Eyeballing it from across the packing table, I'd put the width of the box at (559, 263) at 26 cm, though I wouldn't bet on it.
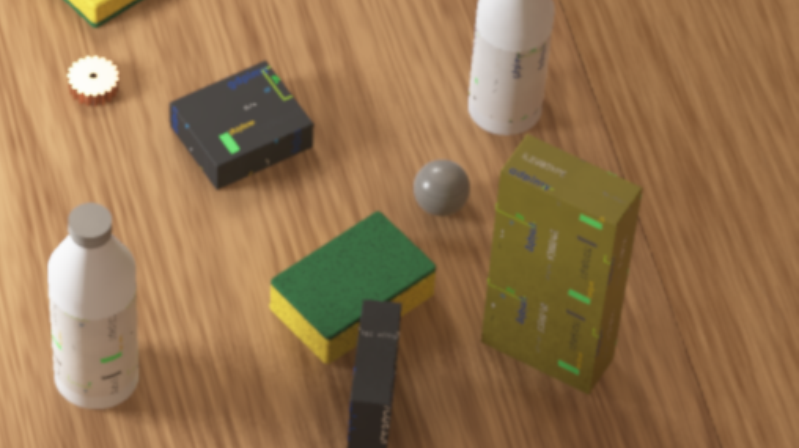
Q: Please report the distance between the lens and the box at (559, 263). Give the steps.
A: Physical size ≈ 9.7 cm
Endpoints: (491, 252), (626, 275)
Apparent size = √((626 - 491)² + (275 - 252)²) = 137 px
Focal length ≈ 3460 px
Depth = focal length · physical size / apparent size = 3460 · 9.7 / 137 = 245.0 cm
